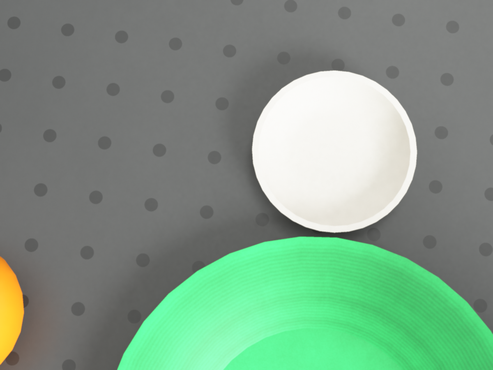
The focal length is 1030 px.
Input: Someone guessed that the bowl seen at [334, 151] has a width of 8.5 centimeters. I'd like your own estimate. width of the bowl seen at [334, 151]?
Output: 7.8 centimeters
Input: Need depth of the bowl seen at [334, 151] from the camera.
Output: 50.9 centimeters
